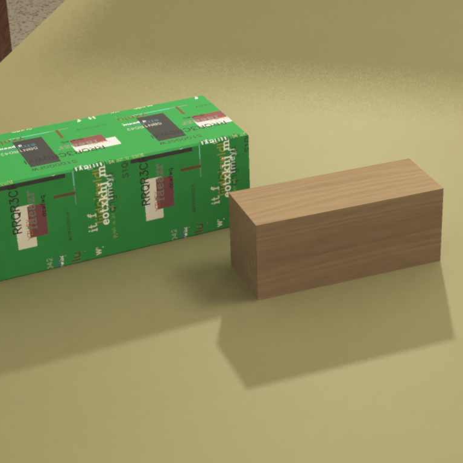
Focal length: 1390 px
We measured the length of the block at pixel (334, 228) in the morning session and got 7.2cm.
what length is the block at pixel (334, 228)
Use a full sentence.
The overall length of the block at pixel (334, 228) works out to 7.2cm.

